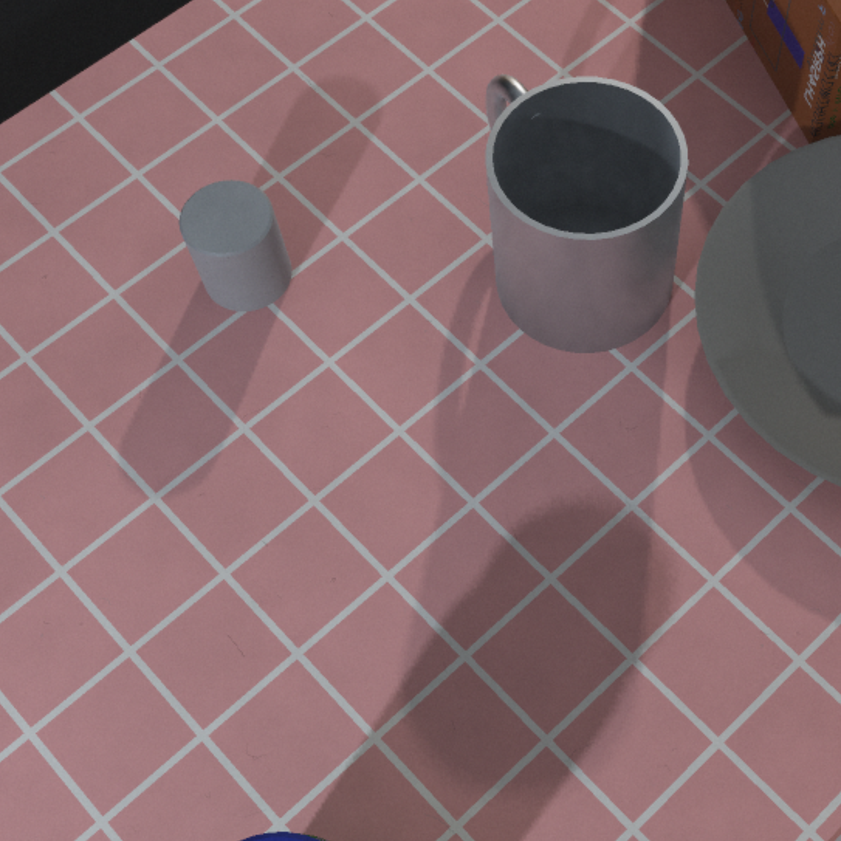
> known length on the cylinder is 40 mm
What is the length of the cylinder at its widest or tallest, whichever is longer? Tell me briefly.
40 mm.
